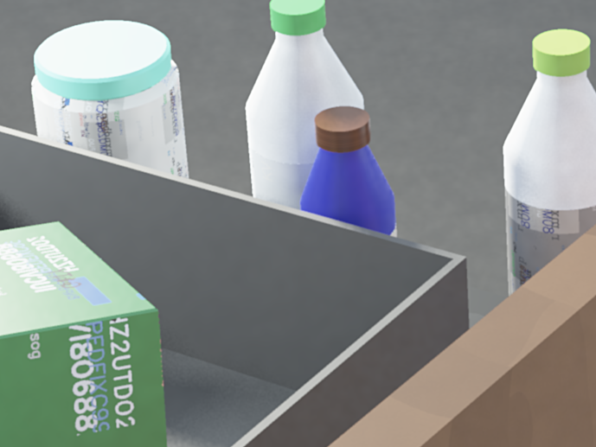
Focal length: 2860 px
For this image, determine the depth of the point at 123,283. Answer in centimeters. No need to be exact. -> 87 cm.
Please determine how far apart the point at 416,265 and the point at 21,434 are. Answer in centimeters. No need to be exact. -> 69 cm.
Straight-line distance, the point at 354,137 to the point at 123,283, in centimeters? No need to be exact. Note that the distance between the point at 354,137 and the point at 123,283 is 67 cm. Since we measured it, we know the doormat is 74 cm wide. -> 67 cm.
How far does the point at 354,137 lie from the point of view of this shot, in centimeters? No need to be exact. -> 153 cm.
